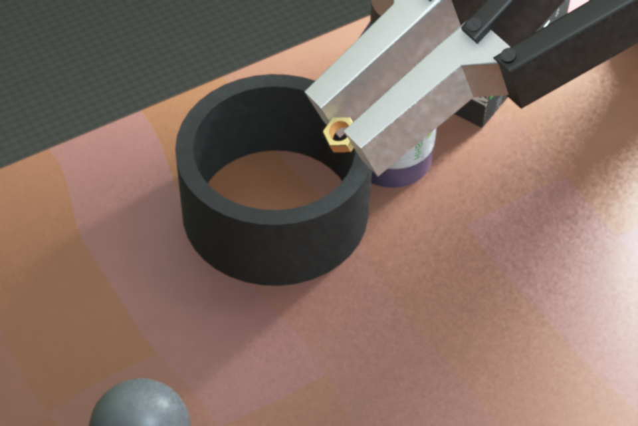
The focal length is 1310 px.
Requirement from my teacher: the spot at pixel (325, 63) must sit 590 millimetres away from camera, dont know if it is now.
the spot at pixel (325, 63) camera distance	712 millimetres
